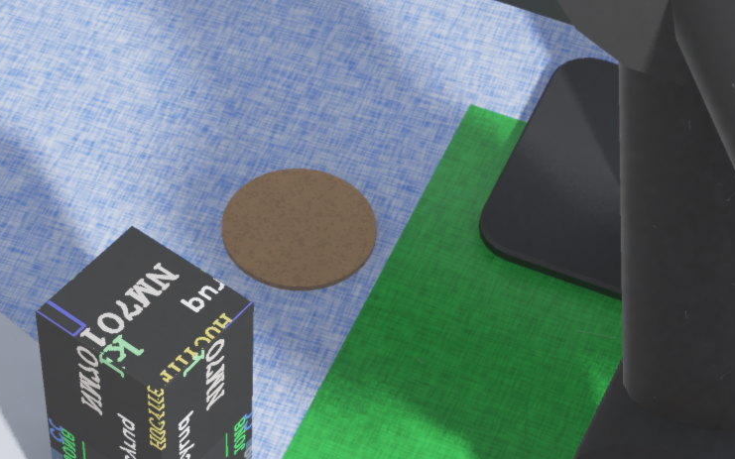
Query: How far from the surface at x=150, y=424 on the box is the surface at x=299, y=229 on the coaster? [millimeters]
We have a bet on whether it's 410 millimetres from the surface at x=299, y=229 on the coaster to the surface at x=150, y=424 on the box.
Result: about 316 millimetres
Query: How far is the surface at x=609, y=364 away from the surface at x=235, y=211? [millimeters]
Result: about 231 millimetres
